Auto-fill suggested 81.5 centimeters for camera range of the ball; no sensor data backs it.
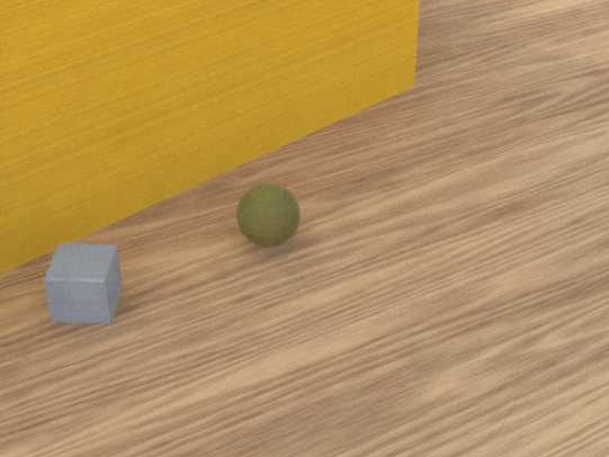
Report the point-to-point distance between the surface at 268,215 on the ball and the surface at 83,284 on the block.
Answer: about 11.8 centimeters
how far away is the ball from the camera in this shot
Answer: about 63.6 centimeters
